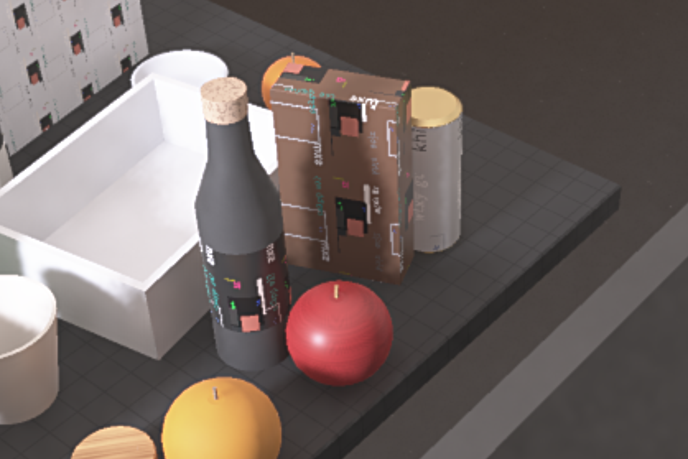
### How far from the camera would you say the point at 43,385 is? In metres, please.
0.935

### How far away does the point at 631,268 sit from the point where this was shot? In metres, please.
0.579

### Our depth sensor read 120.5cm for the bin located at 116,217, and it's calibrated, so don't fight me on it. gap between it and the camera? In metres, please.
1.205

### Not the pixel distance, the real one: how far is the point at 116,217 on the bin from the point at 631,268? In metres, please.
0.678

